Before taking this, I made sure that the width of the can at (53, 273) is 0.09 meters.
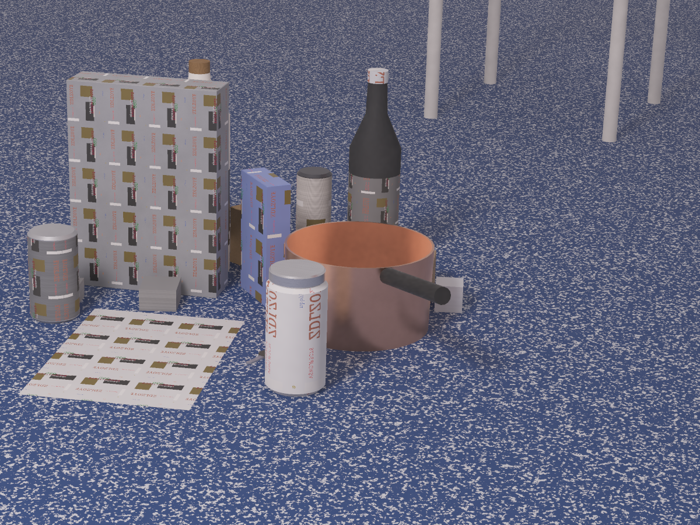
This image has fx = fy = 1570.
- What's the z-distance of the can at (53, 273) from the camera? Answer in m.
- 2.87 meters.
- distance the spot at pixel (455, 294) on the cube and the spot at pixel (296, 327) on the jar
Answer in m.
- 0.53 meters.
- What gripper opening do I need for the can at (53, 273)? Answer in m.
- 0.09 meters.
